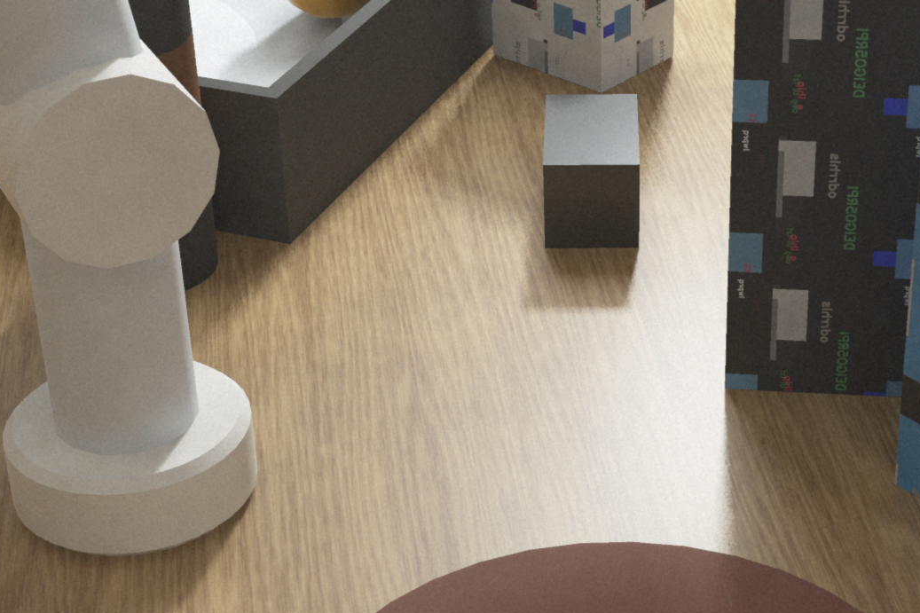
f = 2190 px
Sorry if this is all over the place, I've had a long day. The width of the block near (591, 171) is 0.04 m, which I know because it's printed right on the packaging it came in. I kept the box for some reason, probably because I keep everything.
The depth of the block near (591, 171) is 0.91 m.
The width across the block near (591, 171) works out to 0.04 m.
